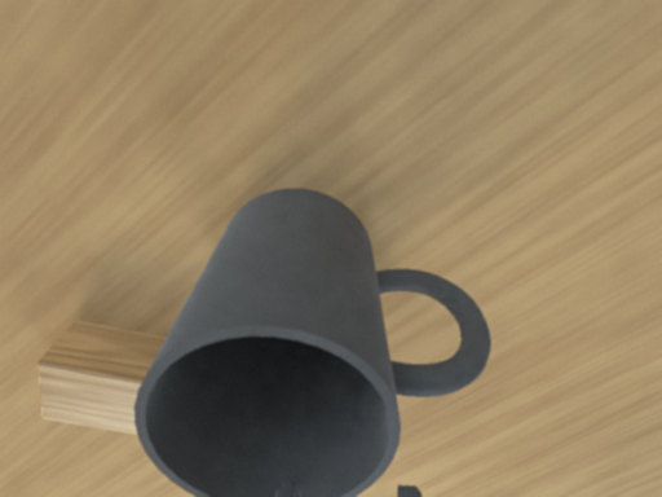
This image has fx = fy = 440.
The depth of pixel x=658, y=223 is 20 cm.
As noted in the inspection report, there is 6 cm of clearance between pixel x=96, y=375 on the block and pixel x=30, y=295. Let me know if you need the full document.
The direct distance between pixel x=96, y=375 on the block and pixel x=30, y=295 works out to 6 cm.
